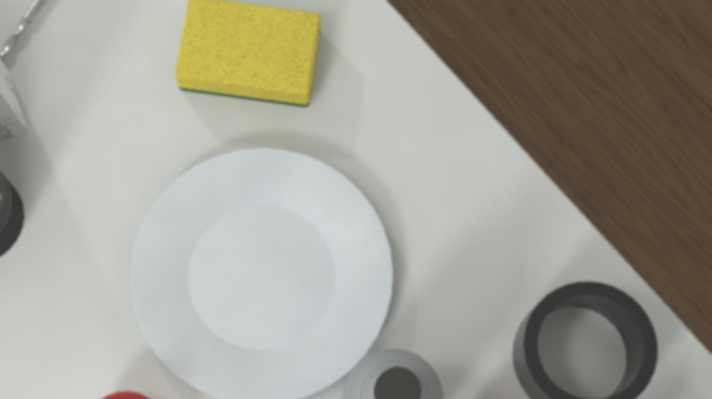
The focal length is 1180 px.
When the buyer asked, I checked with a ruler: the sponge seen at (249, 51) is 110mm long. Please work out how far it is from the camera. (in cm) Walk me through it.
True size ≈ 11.0 cm (given)
Endpoints: (181, 42), (316, 60)
Size in the image = sqrt((316 - 181)^2 + (60 - 42)^2) = 136 px
Depth = focal length * true size / size in the image = 1180 * 11.0 / 136 = 95.4 cm
